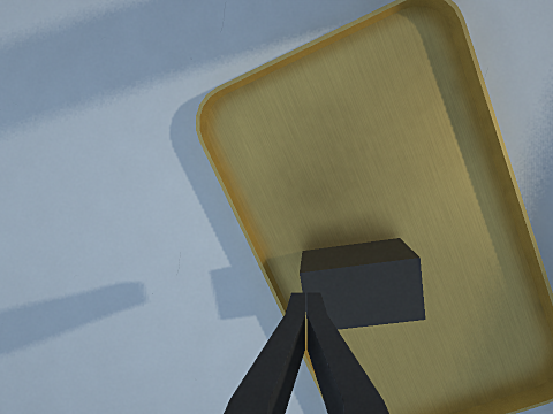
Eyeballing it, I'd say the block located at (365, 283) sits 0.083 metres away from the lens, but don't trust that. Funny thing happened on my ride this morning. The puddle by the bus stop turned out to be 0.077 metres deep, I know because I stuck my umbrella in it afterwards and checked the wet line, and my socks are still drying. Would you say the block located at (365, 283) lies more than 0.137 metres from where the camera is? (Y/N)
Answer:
Y
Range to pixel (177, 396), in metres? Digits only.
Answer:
0.268
